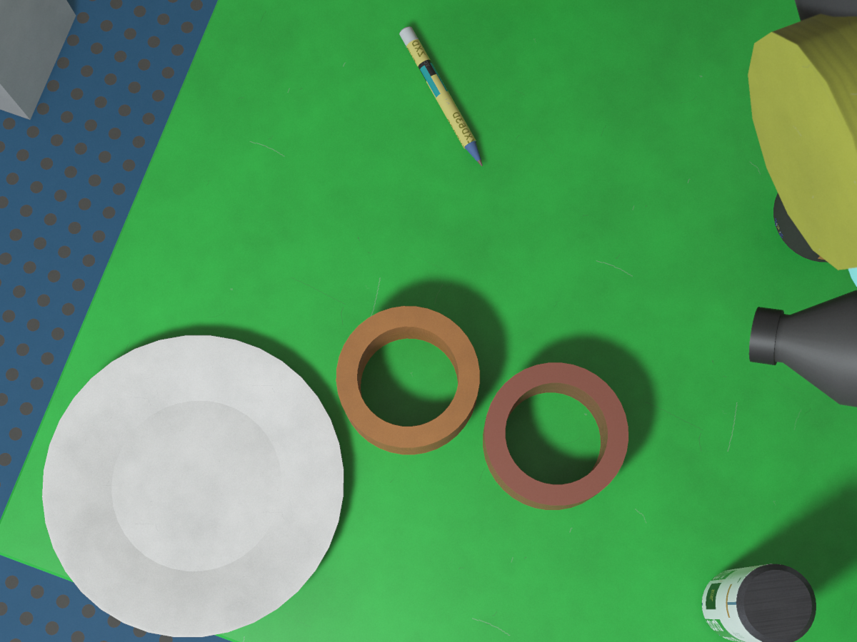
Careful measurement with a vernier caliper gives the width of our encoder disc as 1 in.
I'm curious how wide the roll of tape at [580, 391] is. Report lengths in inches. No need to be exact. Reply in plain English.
4 in or so.
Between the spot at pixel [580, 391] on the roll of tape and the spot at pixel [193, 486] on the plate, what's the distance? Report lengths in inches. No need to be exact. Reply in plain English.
Looks like 12 in.
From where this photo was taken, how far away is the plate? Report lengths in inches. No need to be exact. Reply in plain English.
The camera is 42 in from the plate.
